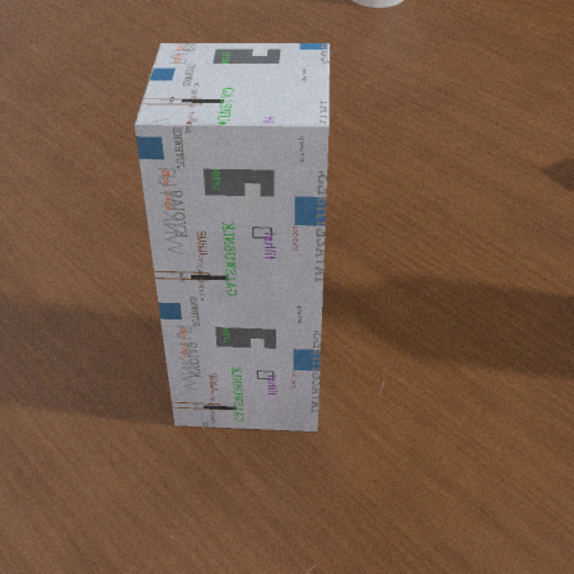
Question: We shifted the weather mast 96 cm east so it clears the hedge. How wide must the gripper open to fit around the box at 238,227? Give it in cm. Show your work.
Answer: Distance from the camera ≈ 37.8 cm
Endpoints: (150, 237), (323, 237)
Size in the image = 323 − 150 = 173 px
Focal length ≈ 870 px
Real size = distance from the camera × size in the image / focal length = 37.8 × 173 / 870 = 7.5 cm
